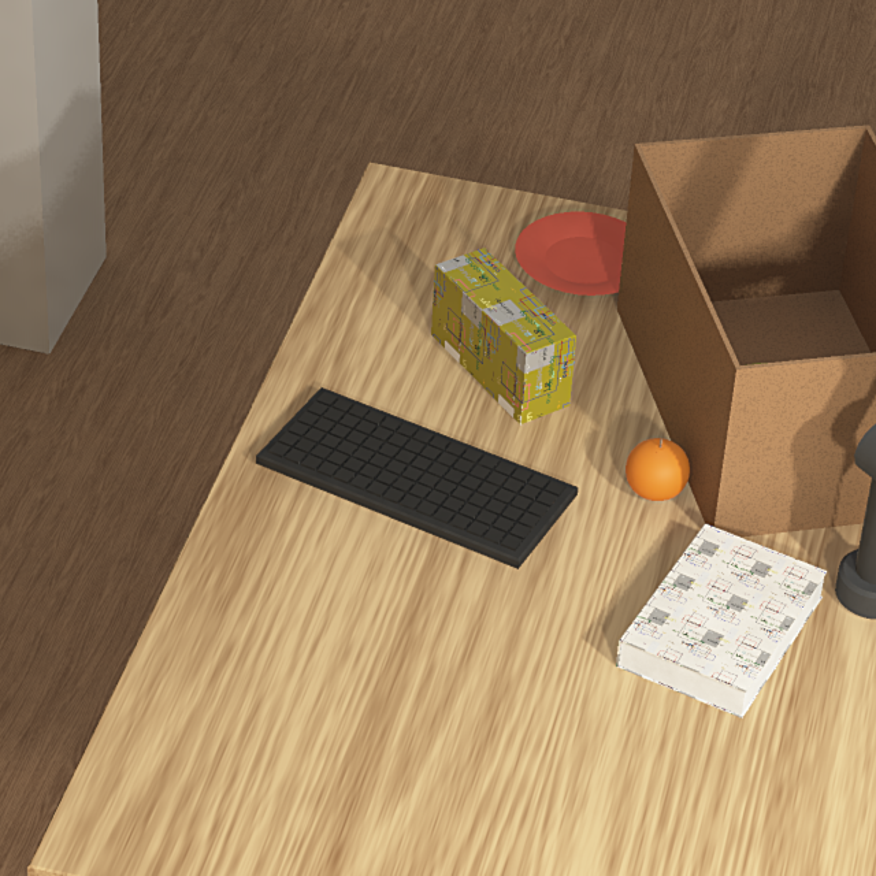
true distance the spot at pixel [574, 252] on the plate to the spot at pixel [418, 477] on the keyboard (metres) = 0.44
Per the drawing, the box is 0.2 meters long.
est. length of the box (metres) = 0.2
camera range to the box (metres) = 3
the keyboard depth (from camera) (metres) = 2.94
